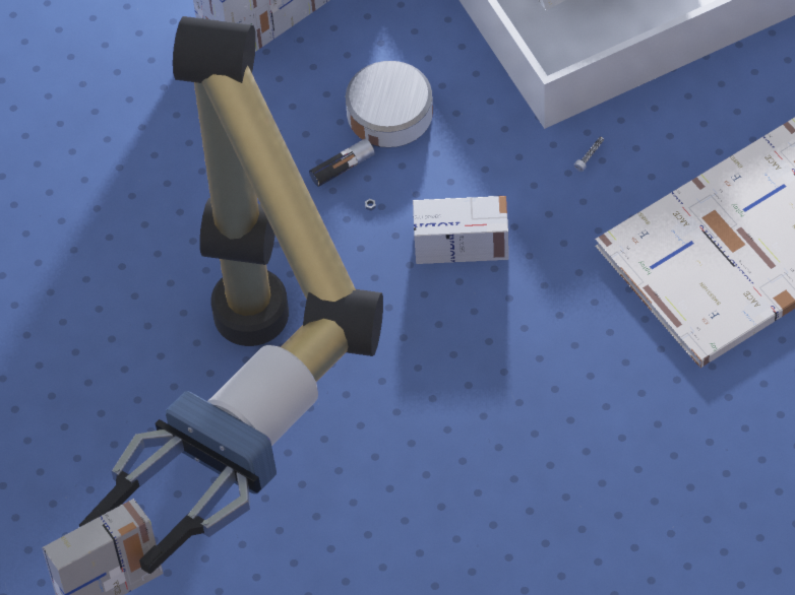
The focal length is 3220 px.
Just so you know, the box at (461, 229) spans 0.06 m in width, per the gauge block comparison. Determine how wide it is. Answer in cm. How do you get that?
Actual size = 6.0 cm (from the question)
There's nothing to calculate: the width is 6.0 cm.
